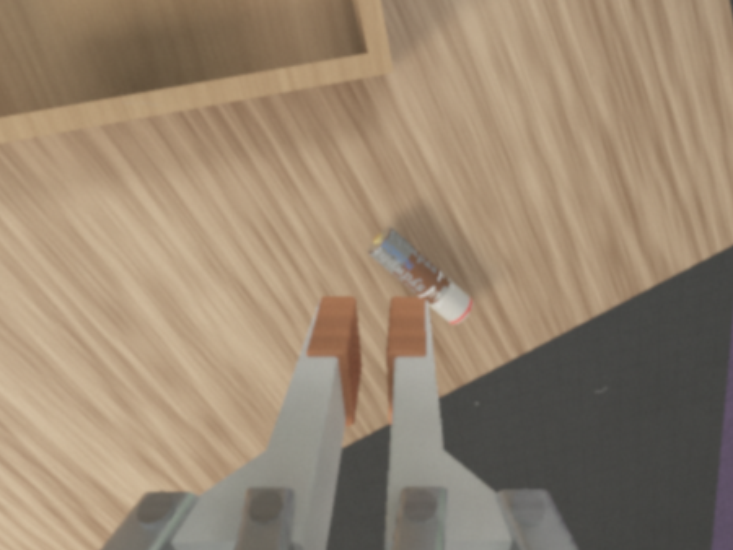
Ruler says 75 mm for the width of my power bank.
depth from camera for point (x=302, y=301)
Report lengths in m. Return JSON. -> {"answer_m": 0.208}
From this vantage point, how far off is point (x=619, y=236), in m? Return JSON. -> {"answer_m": 0.202}
